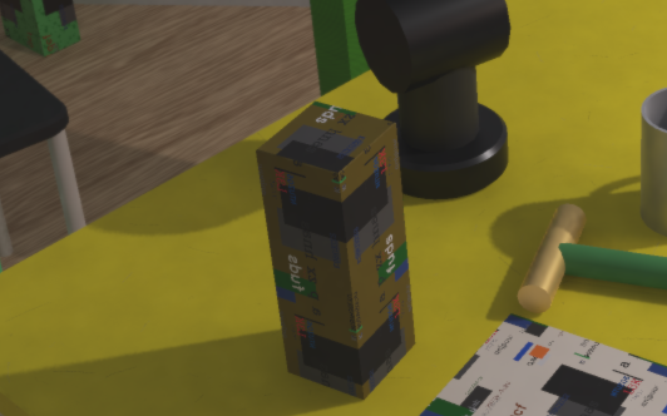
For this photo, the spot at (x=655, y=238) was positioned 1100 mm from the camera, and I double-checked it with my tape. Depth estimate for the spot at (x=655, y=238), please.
1100 mm
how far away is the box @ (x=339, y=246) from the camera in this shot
932 mm
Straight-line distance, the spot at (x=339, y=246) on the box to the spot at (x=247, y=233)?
229 mm
